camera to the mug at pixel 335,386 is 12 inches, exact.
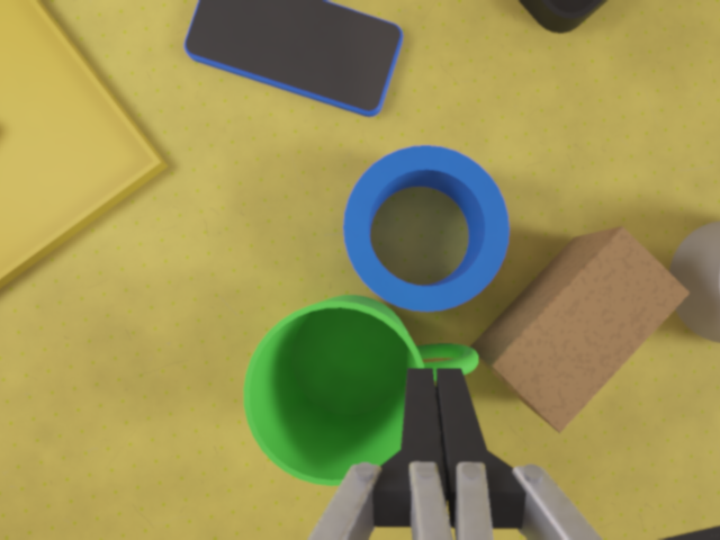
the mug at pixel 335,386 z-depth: 12 inches.
